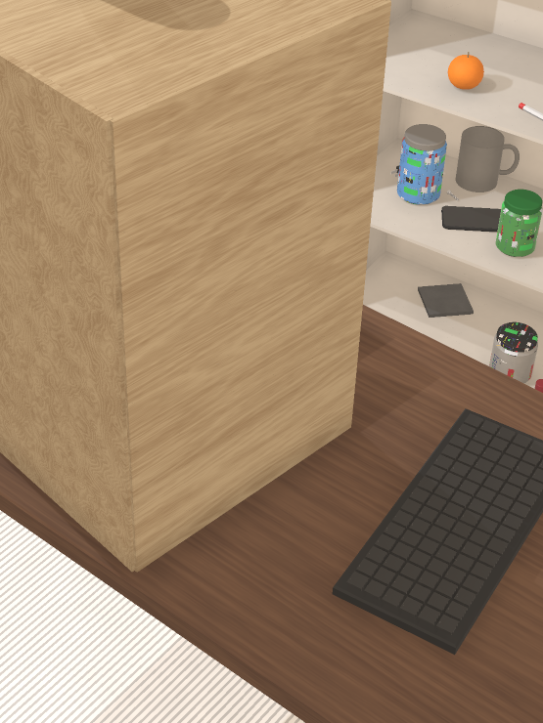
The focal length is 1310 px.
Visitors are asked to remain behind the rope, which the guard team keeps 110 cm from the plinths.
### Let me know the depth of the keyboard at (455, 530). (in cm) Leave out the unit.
132.3

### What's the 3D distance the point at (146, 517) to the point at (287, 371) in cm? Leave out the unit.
19.9

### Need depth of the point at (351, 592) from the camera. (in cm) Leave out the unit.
126.3

